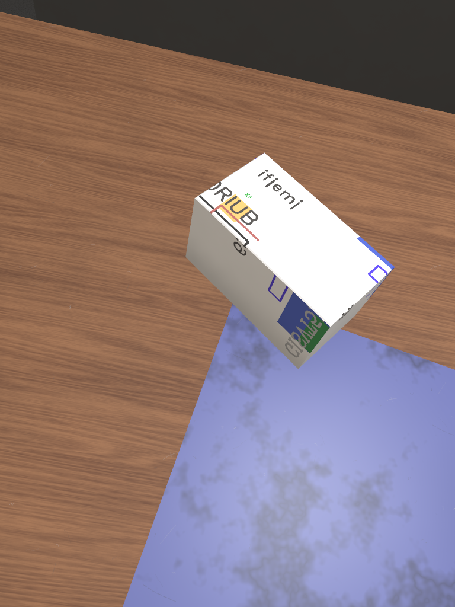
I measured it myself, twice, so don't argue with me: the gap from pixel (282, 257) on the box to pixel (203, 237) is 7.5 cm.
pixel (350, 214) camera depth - 53 cm
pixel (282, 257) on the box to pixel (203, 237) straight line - 7.5 cm
